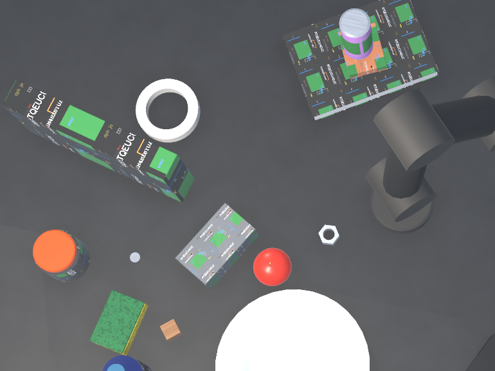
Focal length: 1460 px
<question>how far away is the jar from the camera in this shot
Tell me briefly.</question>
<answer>Somewhere near 2.49 metres.</answer>
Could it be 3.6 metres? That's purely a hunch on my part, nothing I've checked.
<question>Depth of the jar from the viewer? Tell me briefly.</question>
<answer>2.49 metres or so.</answer>
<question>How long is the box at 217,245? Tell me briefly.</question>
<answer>I'd put the box at 217,245 at 0.13 metres.</answer>
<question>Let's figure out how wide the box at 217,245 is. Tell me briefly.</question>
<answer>Something like 0.08 metres.</answer>
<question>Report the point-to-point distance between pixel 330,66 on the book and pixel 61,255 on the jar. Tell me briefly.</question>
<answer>They're about 0.58 metres apart.</answer>
